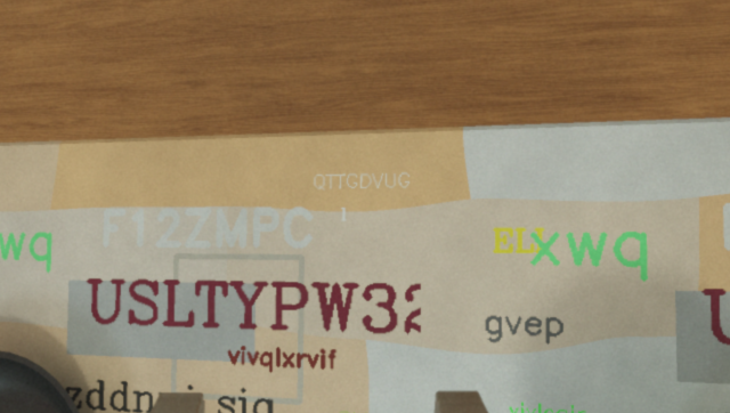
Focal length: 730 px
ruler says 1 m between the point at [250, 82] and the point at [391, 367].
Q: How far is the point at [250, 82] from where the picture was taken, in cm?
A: It's 124.8 cm away.
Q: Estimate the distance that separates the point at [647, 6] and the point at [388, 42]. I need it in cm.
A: I get 40 cm.
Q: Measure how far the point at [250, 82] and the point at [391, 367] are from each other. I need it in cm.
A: Straight line: 100 cm.
